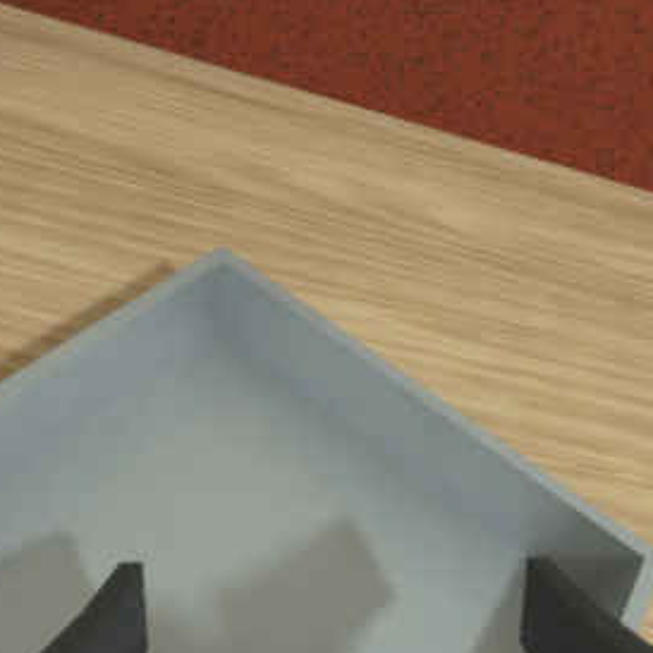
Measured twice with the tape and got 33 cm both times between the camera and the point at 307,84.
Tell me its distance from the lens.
33 cm

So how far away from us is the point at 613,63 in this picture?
31.7 cm

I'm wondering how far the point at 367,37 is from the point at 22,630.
27.2 cm

